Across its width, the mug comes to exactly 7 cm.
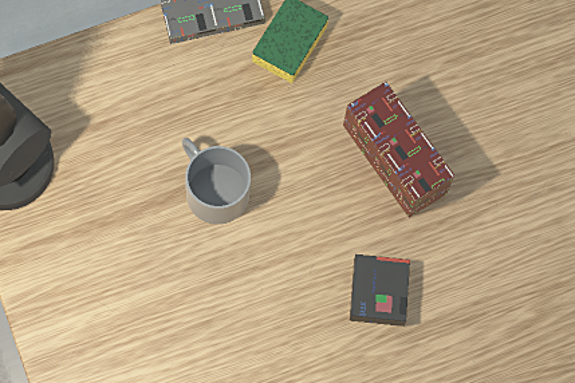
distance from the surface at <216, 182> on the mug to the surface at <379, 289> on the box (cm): 21
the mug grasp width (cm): 7
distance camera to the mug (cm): 201
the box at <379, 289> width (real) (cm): 6
